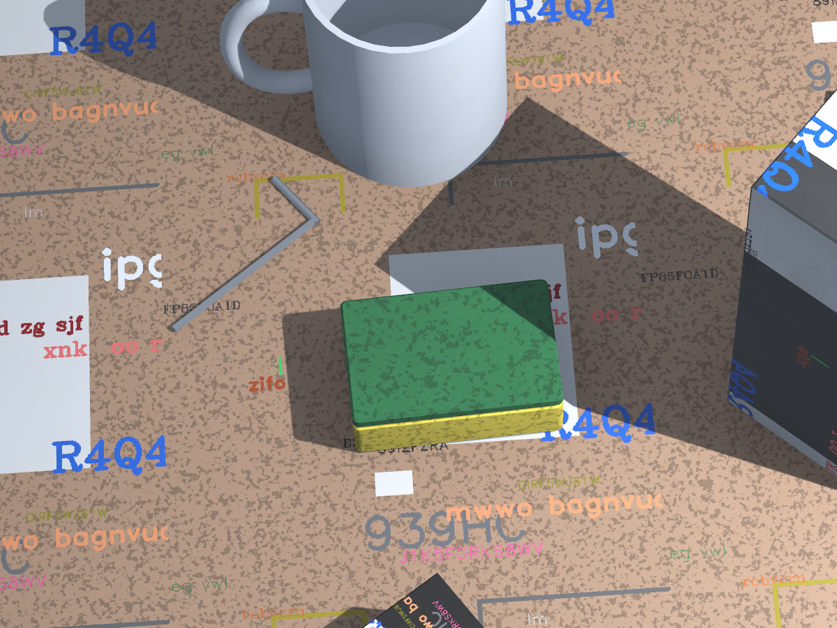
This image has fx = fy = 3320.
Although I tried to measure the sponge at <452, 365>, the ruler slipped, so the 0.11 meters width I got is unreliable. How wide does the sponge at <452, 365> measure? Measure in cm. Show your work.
Distance from the camera ~ 136.6 cm
Edge pixels: (347, 377), (557, 353)
Size in pixels = sqrt((557 - 347)**2 + (377 - 353)**2) = 211 px
Actual size = distance from the camera * size in pixels / focal length = 136.6 * 211 / 3320 = 8.7 cm
